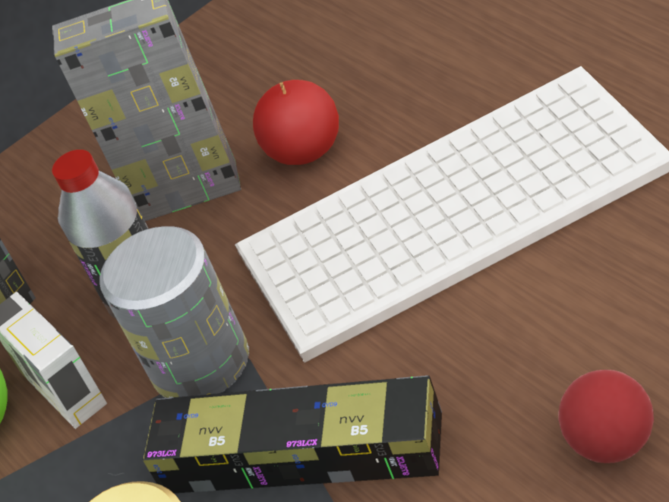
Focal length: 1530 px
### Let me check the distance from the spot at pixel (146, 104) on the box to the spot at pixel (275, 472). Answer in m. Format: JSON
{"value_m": 0.31}

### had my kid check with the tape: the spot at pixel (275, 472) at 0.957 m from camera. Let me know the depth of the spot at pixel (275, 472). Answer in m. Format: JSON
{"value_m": 0.957}

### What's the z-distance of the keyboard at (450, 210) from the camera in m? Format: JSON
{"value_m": 1.075}

